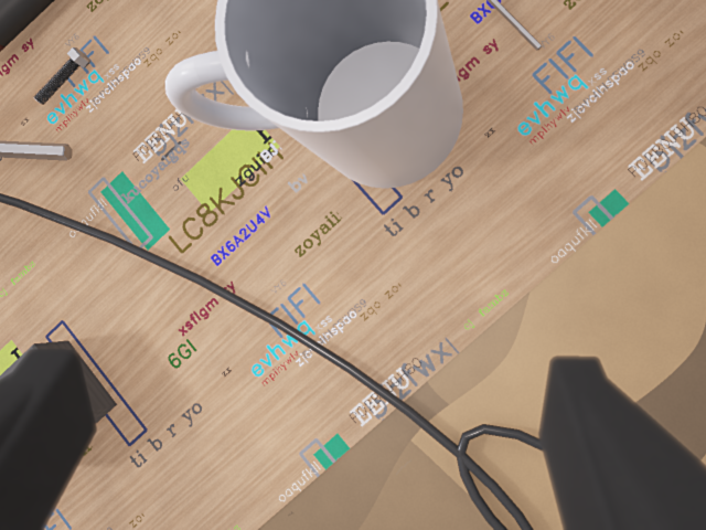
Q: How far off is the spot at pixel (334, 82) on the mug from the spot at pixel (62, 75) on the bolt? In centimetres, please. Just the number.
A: 13.5
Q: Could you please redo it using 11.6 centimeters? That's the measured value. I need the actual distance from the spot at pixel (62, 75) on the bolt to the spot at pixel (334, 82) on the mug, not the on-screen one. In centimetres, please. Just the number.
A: 11.6
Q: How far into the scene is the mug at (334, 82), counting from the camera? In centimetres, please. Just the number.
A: 27.5
